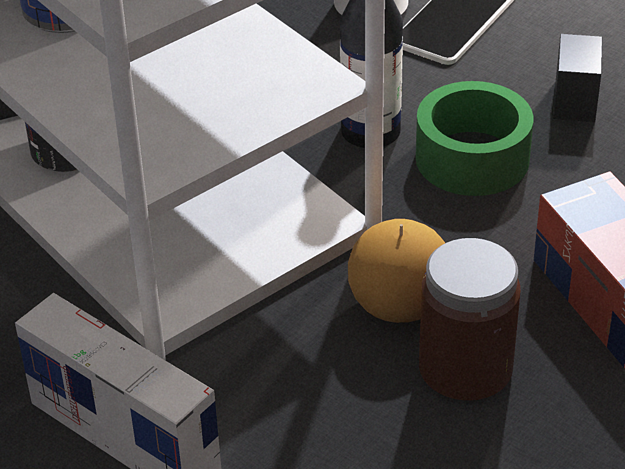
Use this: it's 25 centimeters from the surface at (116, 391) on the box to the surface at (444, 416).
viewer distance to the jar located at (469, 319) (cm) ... 112.6
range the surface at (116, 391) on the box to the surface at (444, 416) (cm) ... 25
